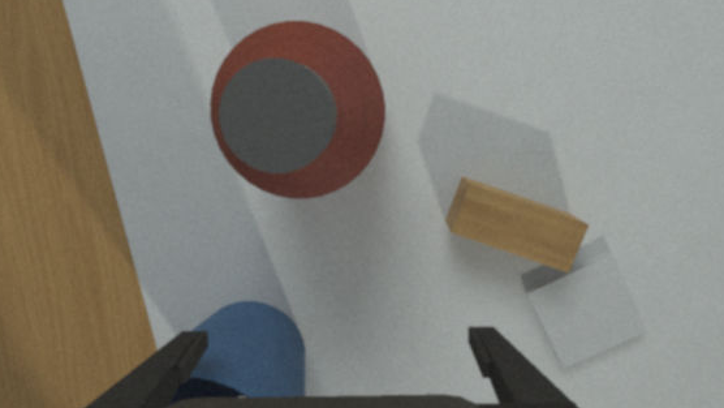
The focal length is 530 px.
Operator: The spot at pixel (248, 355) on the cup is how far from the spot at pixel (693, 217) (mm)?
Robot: 221 mm
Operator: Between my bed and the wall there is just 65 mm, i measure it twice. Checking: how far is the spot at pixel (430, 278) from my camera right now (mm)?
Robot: 272 mm
